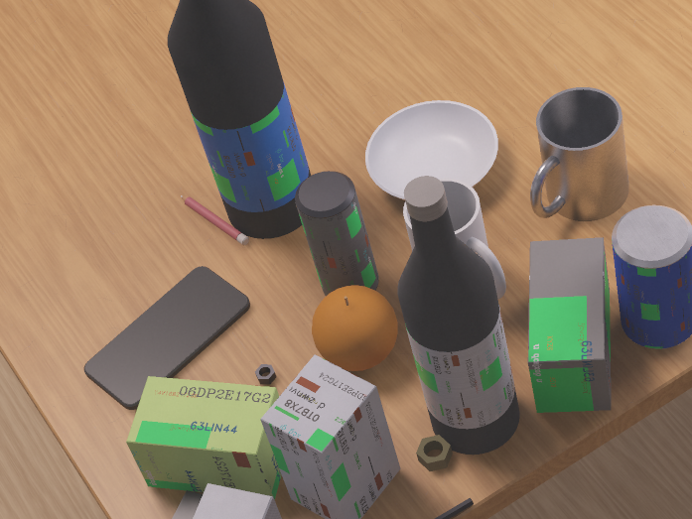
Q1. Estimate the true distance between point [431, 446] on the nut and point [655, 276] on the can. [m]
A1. ~0.24 m.

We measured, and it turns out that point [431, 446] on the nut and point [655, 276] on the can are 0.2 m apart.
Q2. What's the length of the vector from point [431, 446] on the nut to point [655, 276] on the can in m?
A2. 0.2 m.

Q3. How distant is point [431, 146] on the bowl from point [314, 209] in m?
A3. ~0.2 m.

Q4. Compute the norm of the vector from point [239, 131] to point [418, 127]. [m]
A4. ~0.19 m.

